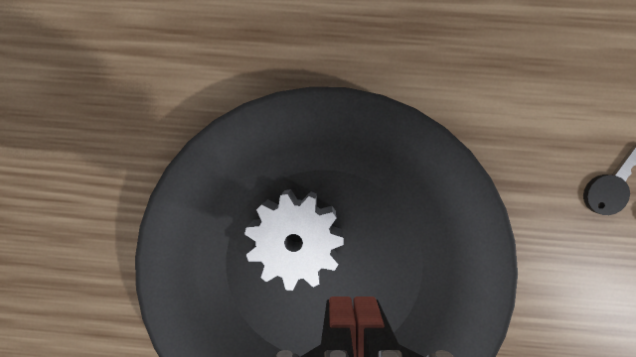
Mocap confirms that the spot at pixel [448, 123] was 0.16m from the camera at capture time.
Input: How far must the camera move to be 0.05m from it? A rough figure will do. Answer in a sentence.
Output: That comes to 0.11m.
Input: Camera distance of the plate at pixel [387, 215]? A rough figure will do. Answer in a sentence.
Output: The distance from the camera to the plate at pixel [387, 215] is 0.16m.
